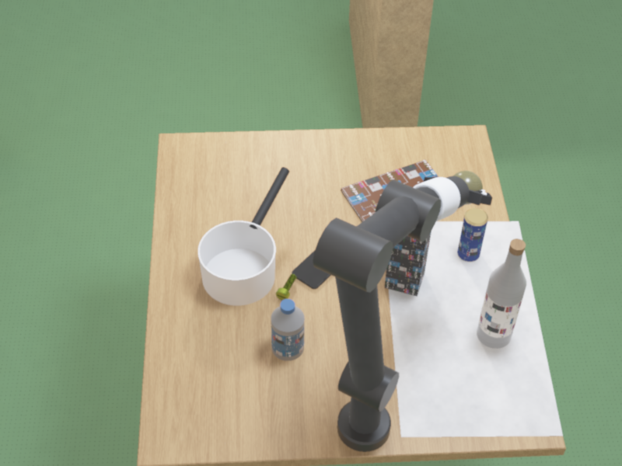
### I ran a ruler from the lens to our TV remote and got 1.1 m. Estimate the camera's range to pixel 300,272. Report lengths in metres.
2.26

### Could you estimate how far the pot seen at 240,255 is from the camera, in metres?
2.29

